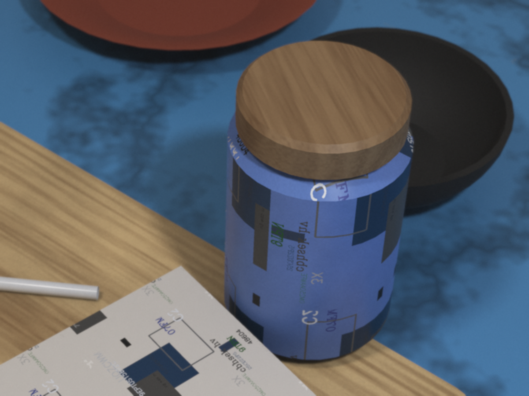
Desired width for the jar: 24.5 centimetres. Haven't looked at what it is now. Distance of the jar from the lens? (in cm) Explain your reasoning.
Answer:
Real size ≈ 6.0 cm
Edges: (226, 198), (405, 202)
Size in the image = √((405 - 226)² + (202 - 198)²) = 179 px
Focal length ≈ 1370 px
Depth = focal length × real size / size in the image = 1370 × 6.0 / 179 = 45.9 cm
